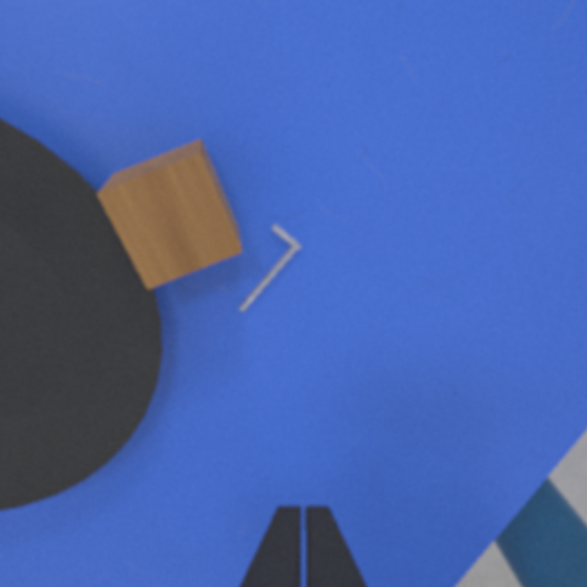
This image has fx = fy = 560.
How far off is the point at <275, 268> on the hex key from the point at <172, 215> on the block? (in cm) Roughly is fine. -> ~8 cm
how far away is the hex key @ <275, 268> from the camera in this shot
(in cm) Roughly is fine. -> ~30 cm
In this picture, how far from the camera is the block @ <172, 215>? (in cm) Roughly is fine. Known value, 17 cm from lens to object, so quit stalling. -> 17 cm
